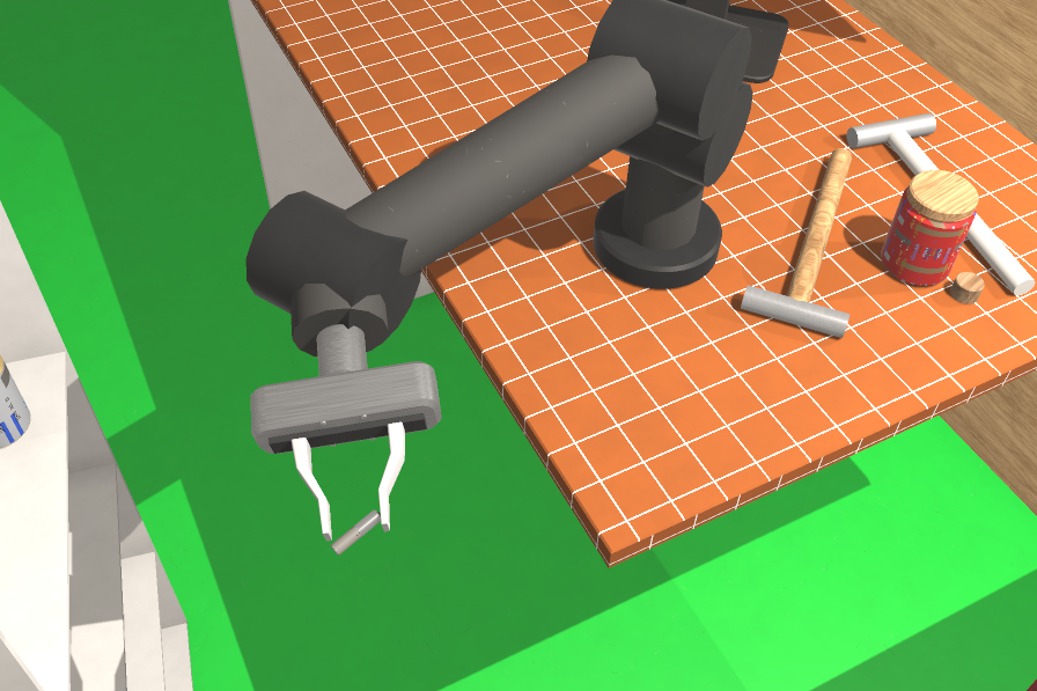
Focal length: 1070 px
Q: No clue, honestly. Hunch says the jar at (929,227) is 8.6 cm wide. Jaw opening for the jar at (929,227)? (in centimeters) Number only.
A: 7.4
